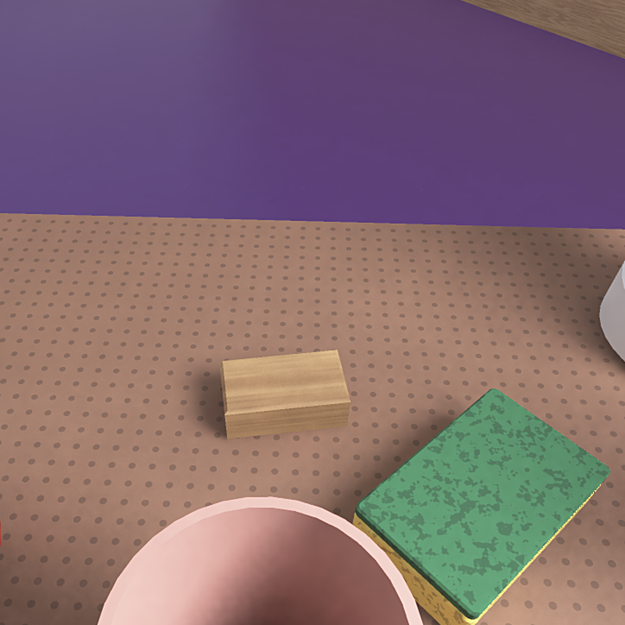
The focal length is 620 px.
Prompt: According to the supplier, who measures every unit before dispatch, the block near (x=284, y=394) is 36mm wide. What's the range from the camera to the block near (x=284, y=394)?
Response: 277mm

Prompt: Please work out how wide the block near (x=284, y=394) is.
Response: 36mm

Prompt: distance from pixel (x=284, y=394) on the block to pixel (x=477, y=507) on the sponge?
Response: 94mm

